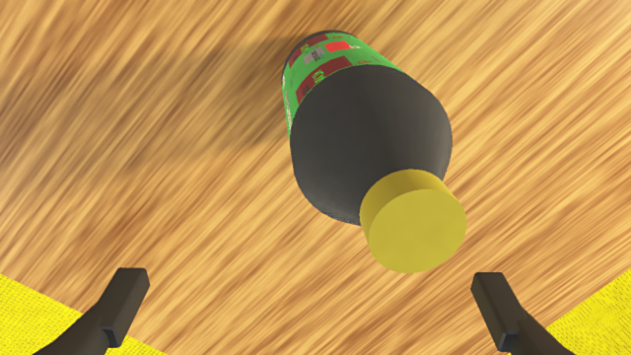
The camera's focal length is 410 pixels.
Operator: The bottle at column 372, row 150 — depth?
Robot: 13.9 centimetres
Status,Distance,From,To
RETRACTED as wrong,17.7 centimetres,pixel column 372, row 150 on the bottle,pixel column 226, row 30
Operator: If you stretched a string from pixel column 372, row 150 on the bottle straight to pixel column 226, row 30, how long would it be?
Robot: 17.2 centimetres
